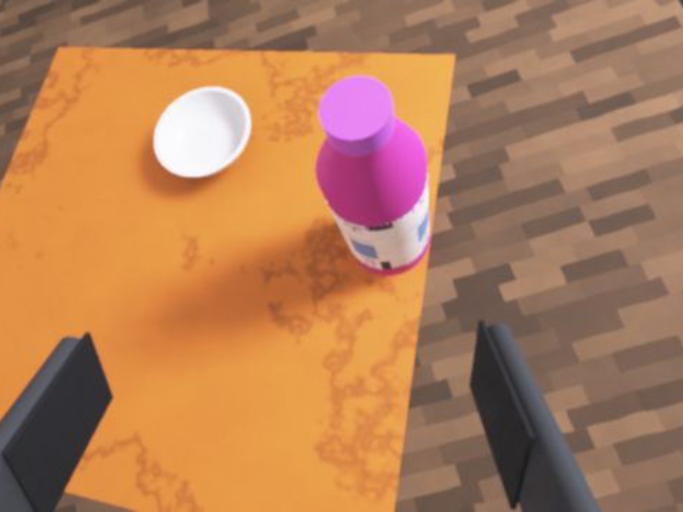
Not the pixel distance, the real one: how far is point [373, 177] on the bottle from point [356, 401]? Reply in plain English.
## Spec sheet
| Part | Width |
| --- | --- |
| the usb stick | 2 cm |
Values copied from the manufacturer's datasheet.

15.6 cm

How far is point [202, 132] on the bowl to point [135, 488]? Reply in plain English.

They're about 26.1 cm apart.

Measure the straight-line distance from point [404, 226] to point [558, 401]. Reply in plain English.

I get 14.2 cm.

